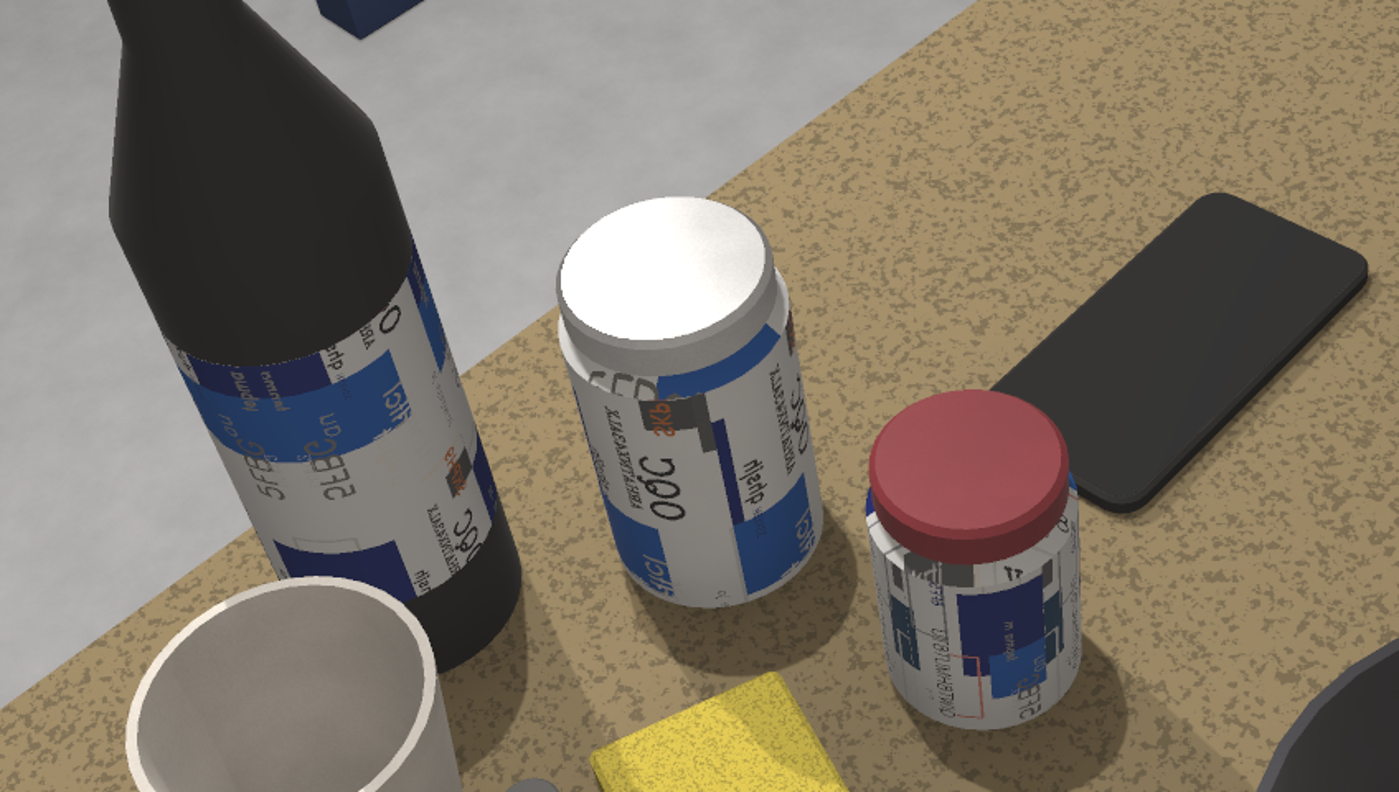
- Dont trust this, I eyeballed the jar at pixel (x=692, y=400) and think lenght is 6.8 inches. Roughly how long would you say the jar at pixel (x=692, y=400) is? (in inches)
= 5.3
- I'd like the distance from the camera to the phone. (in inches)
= 28.1
